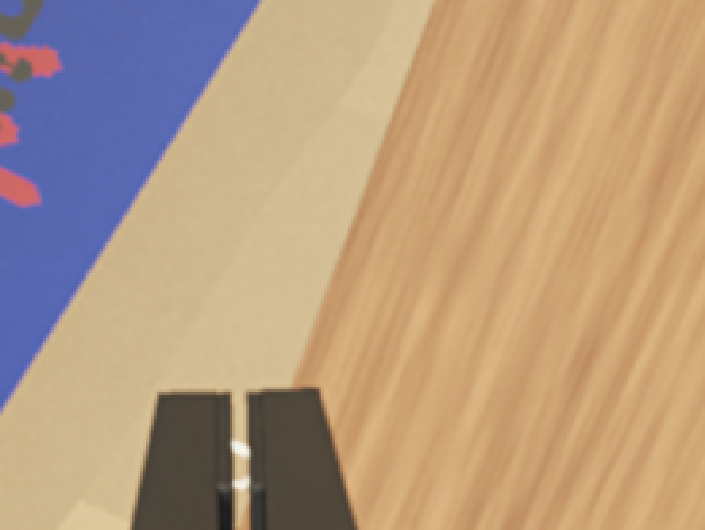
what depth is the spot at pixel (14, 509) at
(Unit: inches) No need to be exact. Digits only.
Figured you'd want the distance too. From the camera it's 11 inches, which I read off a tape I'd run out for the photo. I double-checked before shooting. 11
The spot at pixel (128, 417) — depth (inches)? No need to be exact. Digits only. 11
